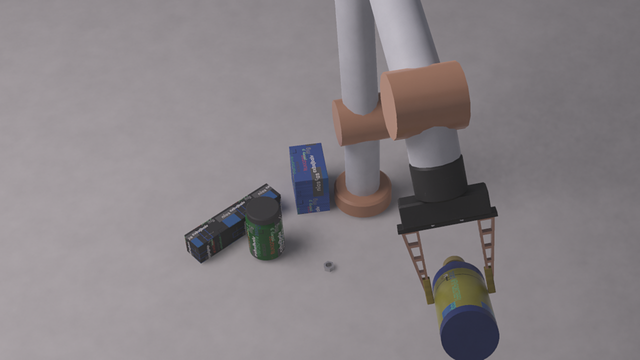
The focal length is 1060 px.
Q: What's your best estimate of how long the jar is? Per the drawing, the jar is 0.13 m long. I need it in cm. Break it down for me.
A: Actual size ≈ 13.0 cm (given)
No estimate is needed, so the answer is 13.0 cm.
